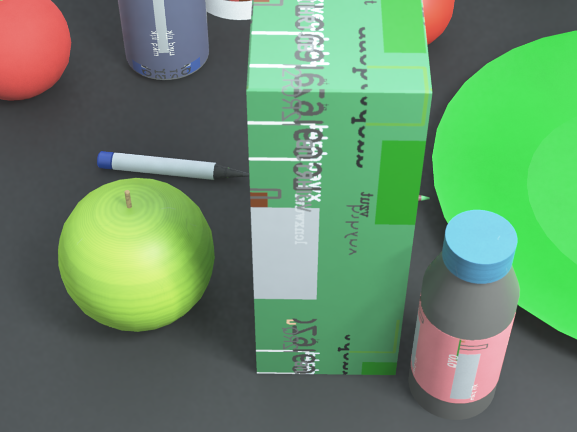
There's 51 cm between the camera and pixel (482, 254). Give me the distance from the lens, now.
According to the information above, 51 cm.
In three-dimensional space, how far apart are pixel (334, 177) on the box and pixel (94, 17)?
It comes to 39.1 cm.
